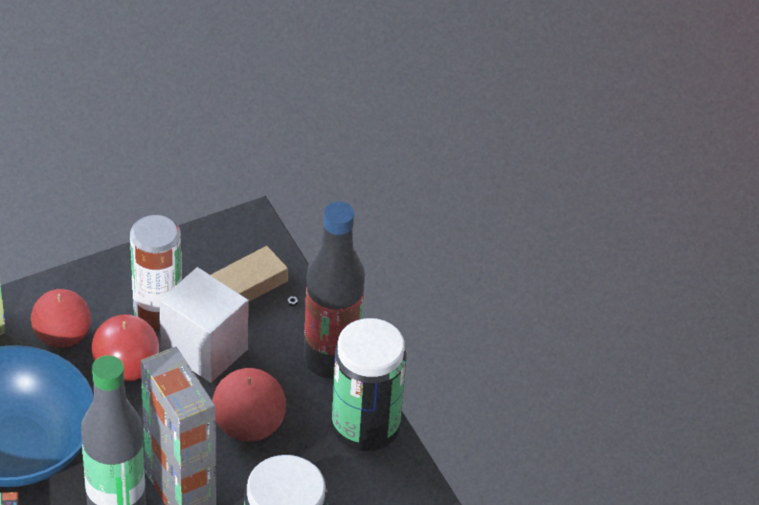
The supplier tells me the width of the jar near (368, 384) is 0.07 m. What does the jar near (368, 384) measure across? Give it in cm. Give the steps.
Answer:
True size ≈ 7.0 cm (your figure)
Answer: 7.0 cm
